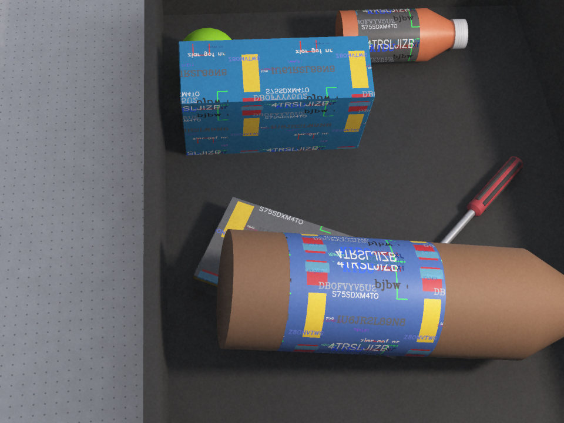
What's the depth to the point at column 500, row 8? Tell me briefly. The point at column 500, row 8 is at a depth of 37.8 inches.
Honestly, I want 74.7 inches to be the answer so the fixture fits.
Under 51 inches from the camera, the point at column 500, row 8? Yes
